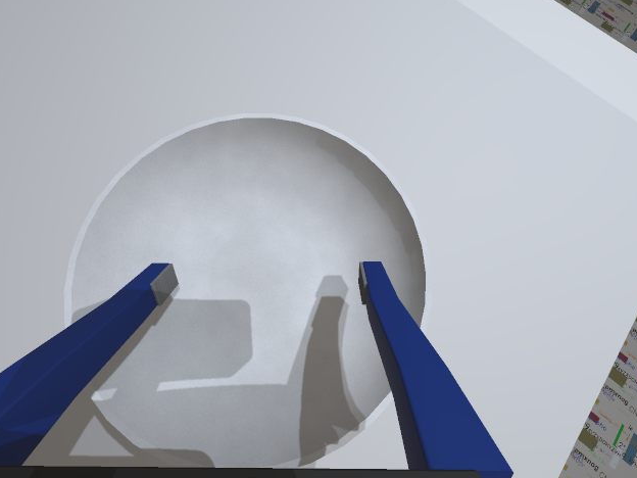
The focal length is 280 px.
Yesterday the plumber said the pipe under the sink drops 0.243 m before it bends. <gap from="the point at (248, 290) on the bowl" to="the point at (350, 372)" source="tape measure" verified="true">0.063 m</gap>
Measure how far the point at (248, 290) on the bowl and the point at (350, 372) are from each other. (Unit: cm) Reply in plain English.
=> The stated value is 6.3 cm.
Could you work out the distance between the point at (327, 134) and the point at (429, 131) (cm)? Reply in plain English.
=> Straight line: 8.4 cm.
